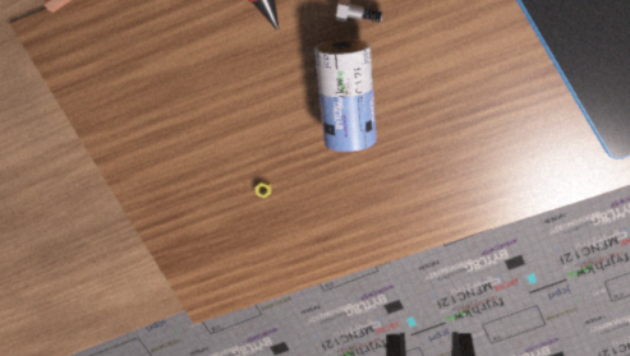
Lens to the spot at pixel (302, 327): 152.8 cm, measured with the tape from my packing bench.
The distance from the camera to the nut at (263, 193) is 52 cm.
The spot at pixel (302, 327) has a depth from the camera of 152.8 cm.
